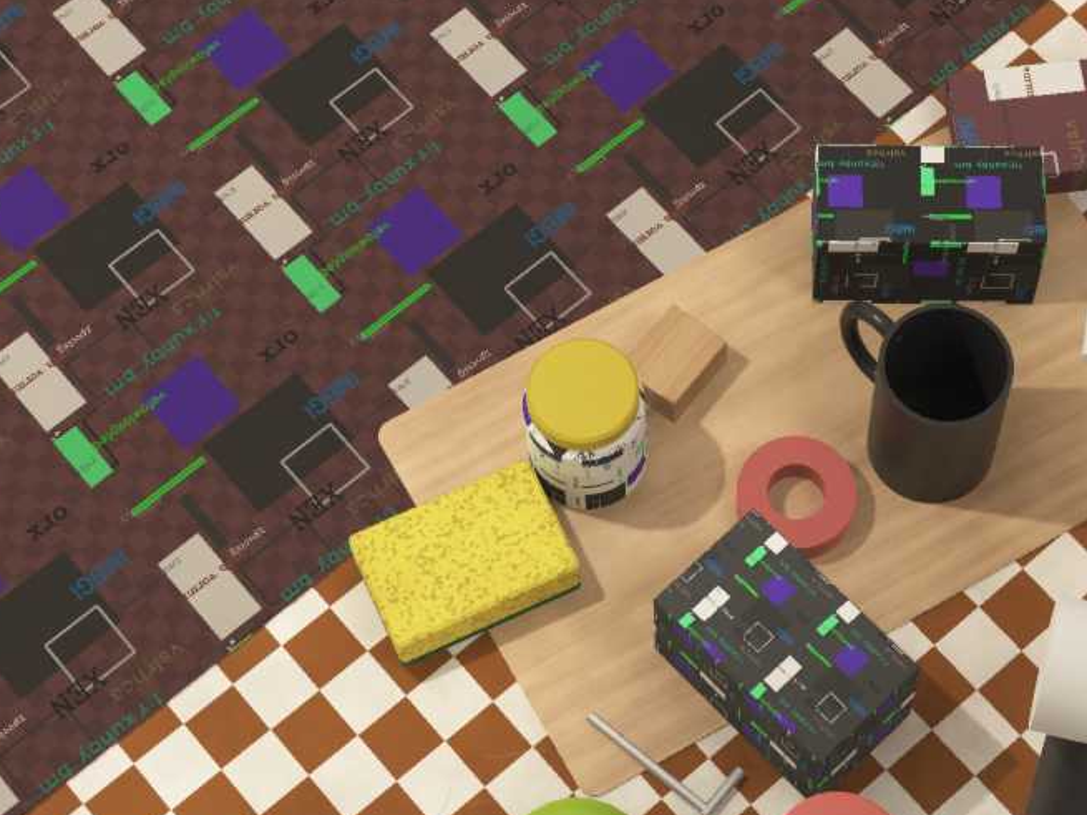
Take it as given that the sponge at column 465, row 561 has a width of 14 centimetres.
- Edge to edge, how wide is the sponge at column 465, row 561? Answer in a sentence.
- Measured across, the sponge at column 465, row 561 comes to 14 centimetres.
